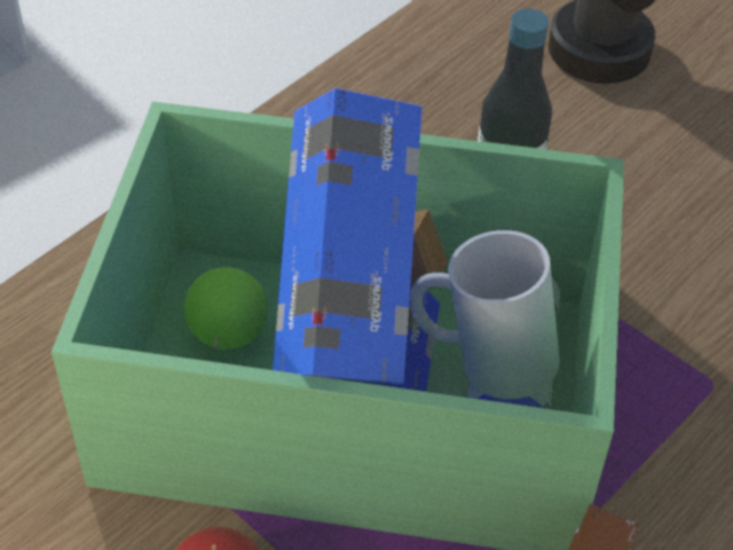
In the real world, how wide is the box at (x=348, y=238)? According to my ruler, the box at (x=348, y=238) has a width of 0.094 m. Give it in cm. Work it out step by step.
Actual size ≈ 9.4 cm, as given
There's nothing to calculate: the width is 9.4 cm.
